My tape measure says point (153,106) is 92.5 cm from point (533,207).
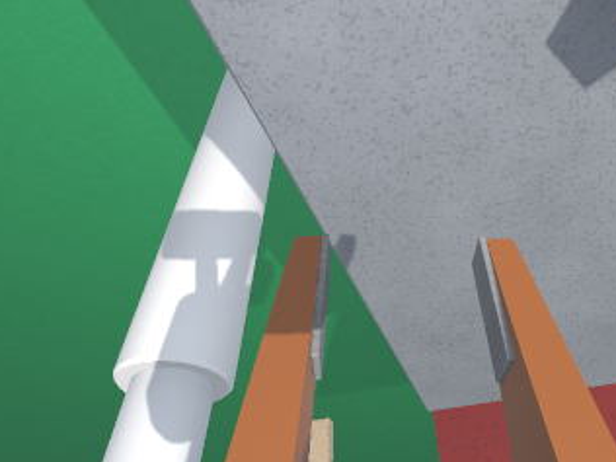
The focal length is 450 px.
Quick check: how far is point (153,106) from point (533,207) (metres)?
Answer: From what you told me, 0.925 m.
